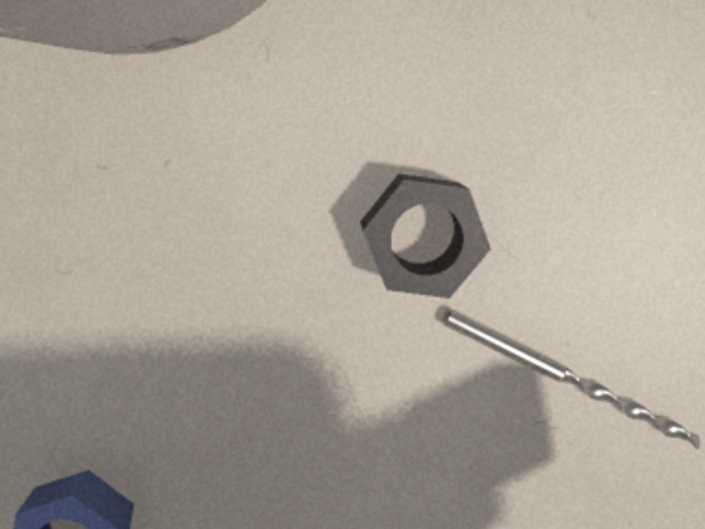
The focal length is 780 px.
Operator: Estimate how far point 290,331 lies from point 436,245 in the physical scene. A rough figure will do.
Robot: 3 centimetres
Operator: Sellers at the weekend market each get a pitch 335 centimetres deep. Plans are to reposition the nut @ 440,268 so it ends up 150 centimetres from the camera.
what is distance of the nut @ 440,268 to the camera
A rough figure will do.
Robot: 14 centimetres
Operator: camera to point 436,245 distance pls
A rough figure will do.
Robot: 14 centimetres
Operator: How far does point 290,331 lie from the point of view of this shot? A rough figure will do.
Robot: 15 centimetres
